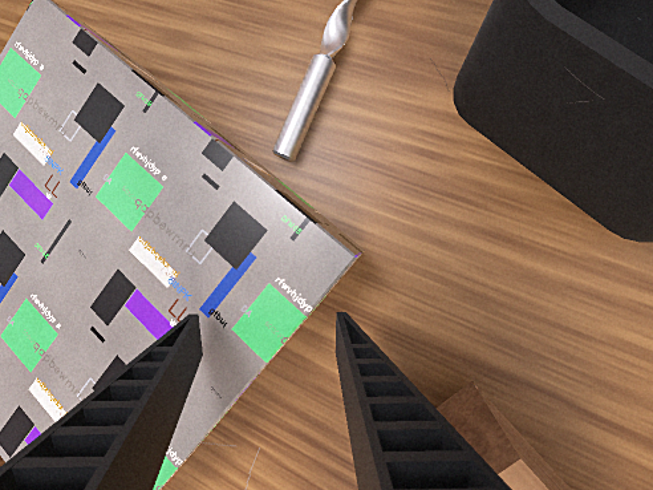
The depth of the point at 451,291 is 16 cm.
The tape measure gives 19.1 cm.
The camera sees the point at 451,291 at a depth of 19.1 cm.
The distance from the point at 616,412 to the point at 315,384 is 14.8 cm.
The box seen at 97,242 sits 15.1 cm from the camera.
